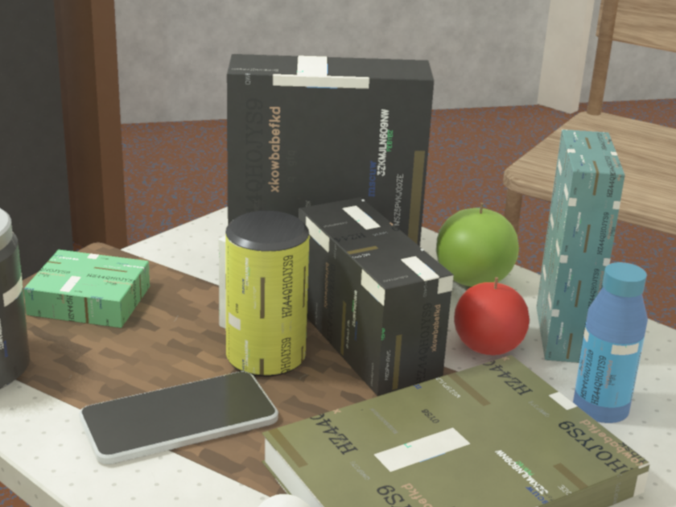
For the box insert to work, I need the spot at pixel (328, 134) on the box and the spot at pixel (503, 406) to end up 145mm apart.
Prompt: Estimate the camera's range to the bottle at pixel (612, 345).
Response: 823mm from the camera.

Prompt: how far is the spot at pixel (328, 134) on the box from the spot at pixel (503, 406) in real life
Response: Around 291mm.

